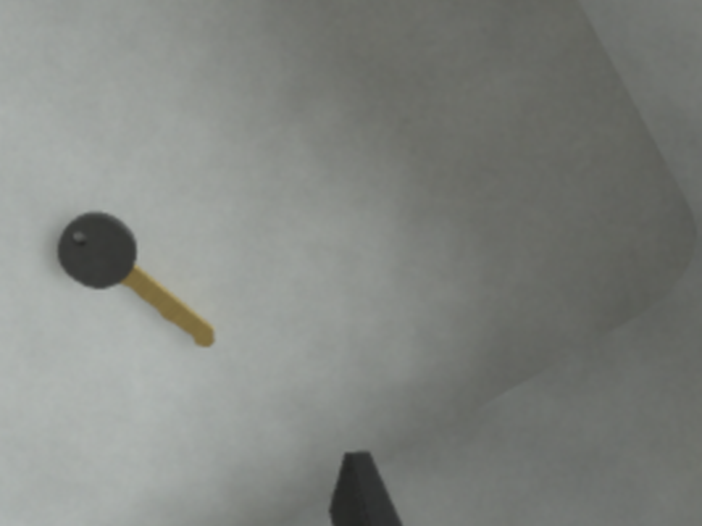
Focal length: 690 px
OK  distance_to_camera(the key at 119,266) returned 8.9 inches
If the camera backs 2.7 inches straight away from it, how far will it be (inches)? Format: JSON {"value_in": 11.6}
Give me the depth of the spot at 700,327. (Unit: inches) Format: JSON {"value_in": 10.5}
